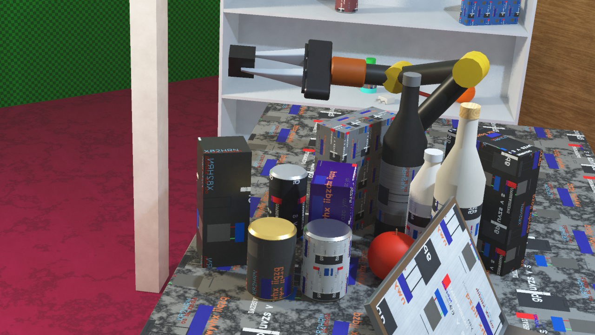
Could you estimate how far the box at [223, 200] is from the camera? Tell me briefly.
The depth at the box at [223, 200] is 1.35 metres.

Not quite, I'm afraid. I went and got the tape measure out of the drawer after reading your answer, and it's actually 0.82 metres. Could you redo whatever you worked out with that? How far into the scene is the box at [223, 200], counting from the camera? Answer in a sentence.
Seen from the camera, the box at [223, 200] lies at a depth of 0.82 metres.

